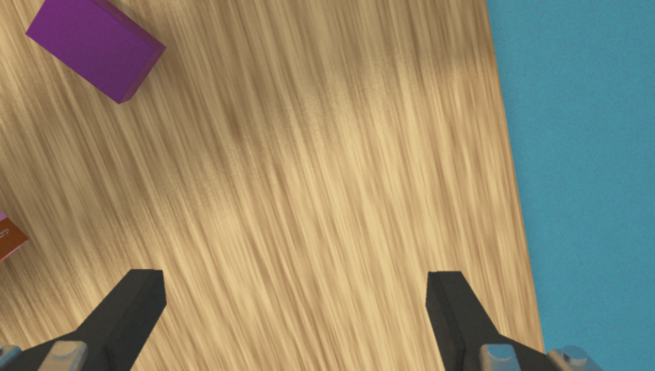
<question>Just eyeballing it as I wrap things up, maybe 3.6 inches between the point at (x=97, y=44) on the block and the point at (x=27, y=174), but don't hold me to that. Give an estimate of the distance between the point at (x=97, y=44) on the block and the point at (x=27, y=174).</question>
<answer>About 4.4 inches</answer>
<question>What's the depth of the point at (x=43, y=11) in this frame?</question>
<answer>About 11.4 inches</answer>
